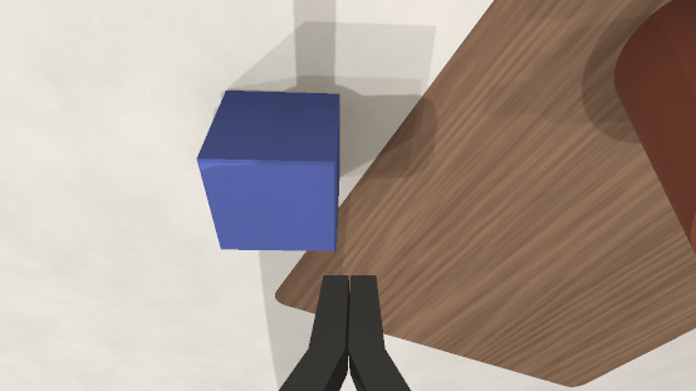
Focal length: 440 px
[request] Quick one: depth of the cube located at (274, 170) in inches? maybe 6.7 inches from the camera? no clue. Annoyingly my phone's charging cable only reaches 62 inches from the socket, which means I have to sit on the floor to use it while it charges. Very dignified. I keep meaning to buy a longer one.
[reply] 6 inches
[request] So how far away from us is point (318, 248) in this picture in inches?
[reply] 7.1 inches
